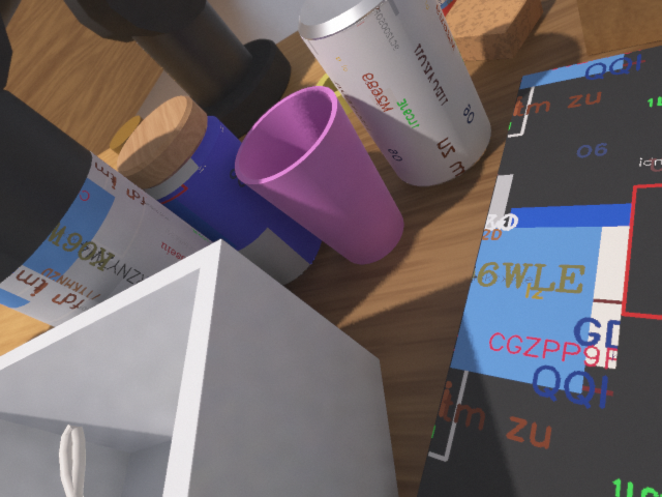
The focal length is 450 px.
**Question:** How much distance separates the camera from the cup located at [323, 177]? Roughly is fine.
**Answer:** The cup located at [323, 177] sits 22cm from the camera.

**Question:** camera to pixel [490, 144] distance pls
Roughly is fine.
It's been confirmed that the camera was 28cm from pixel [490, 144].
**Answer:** The range from the camera to pixel [490, 144] is 28cm.

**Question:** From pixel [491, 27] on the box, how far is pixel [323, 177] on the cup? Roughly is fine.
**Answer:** As the crow flies, pixel [491, 27] on the box to pixel [323, 177] on the cup is 19cm.

